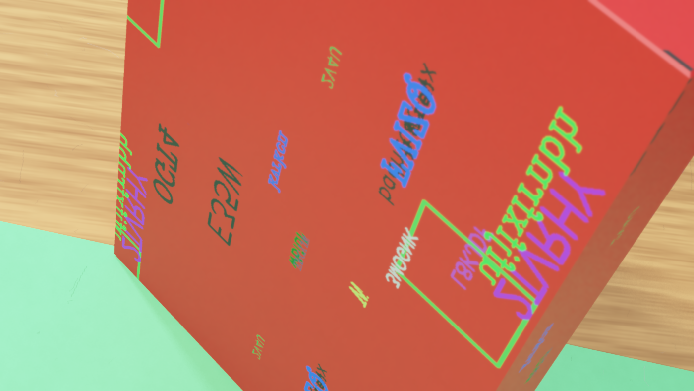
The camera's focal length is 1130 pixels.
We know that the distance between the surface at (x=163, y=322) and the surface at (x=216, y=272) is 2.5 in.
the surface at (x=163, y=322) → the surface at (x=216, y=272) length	2.5 in.
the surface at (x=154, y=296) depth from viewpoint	19.6 in.
